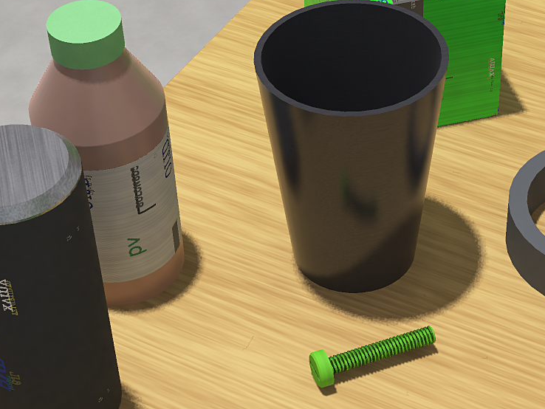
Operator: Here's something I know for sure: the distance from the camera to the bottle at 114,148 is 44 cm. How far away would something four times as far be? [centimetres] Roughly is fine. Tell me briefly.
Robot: That comes to 176 cm.
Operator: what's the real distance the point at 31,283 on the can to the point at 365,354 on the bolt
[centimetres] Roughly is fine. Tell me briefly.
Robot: Straight line: 12 cm.
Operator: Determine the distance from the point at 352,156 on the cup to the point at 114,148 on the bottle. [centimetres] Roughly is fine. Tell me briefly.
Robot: I get 7 cm.
